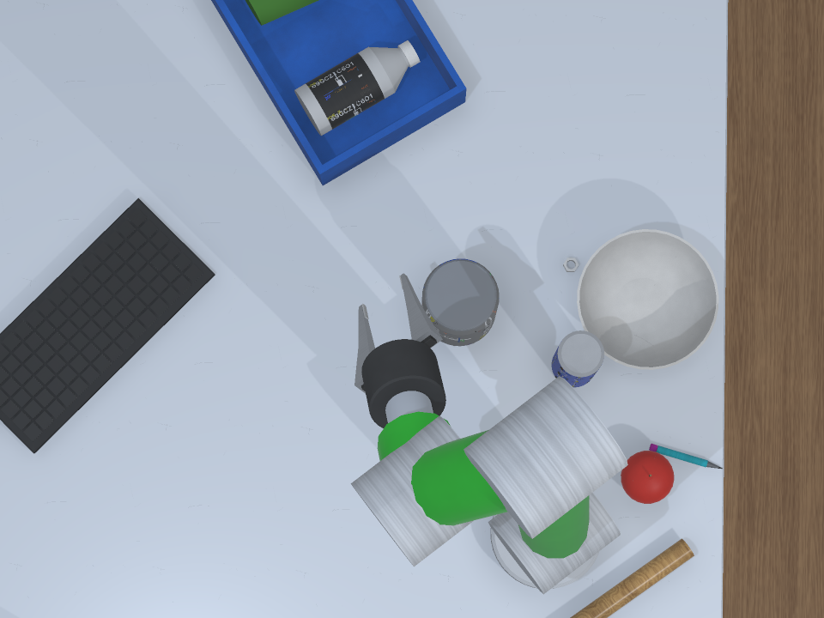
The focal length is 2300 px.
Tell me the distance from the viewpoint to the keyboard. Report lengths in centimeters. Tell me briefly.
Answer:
Roughly 273 centimetres.
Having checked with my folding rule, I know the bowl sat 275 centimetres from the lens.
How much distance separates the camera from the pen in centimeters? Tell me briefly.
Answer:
The camera is 272 centimetres from the pen.
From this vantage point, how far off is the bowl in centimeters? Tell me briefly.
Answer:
The answer is 275 centimetres.
